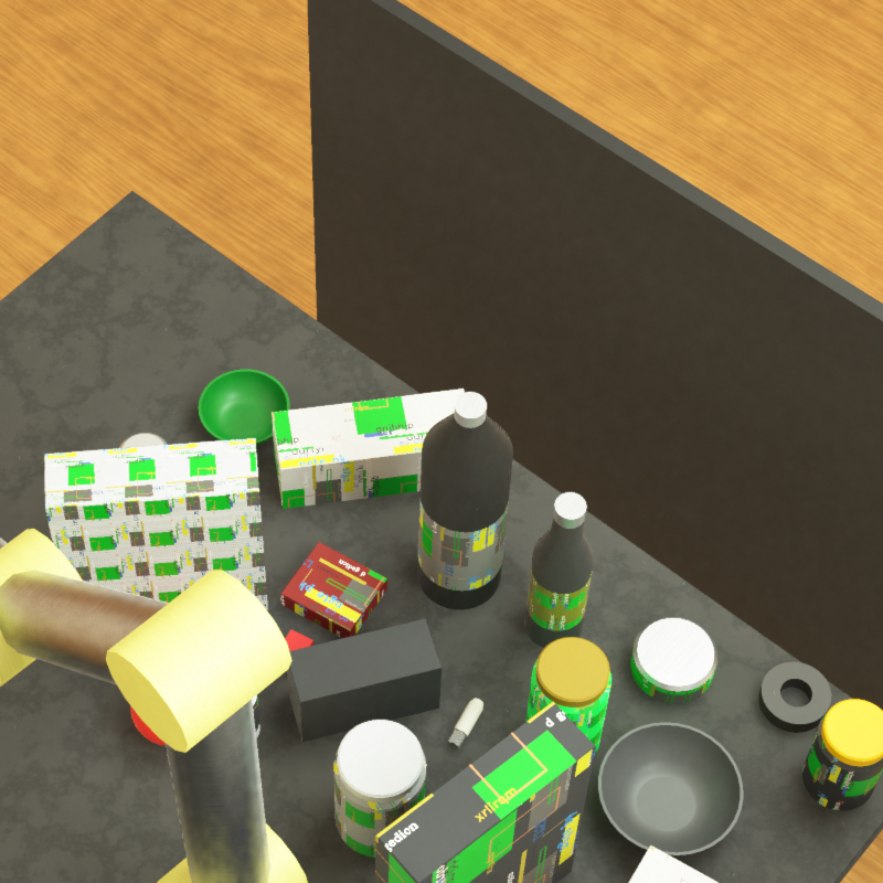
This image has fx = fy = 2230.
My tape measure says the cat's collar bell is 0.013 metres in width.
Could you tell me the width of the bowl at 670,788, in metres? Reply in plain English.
0.14 metres, roughly.

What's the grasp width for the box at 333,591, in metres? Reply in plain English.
Around 0.09 metres, I'd say.

